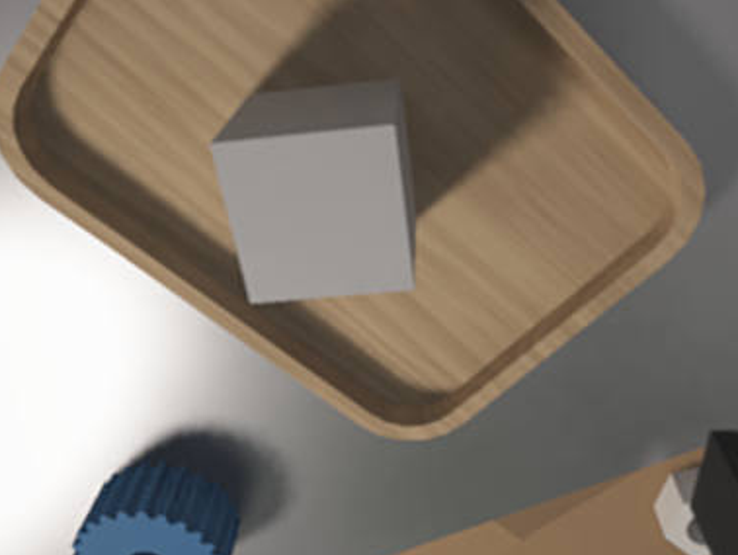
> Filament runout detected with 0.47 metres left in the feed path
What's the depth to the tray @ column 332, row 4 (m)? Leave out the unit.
0.16
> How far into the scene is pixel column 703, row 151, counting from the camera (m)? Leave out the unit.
0.17
